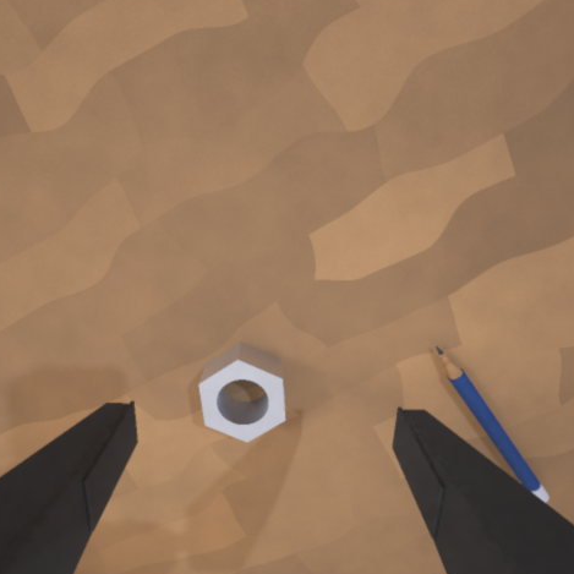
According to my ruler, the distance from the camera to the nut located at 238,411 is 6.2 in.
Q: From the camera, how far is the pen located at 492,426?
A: 6.5 in.
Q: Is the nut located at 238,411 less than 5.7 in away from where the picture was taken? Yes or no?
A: no
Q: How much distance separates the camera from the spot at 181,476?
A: The camera is 6.9 in from the spot at 181,476.
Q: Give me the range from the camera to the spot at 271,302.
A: 6.1 in from the camera.
